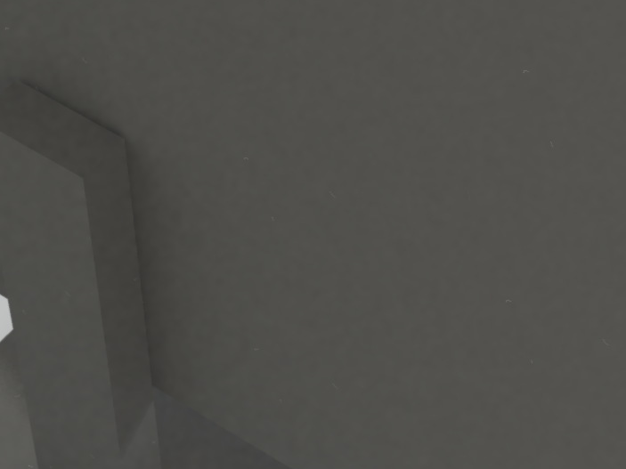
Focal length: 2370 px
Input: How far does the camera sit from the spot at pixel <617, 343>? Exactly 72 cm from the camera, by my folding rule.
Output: 72 cm
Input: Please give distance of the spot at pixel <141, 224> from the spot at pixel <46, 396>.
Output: 11.7 cm
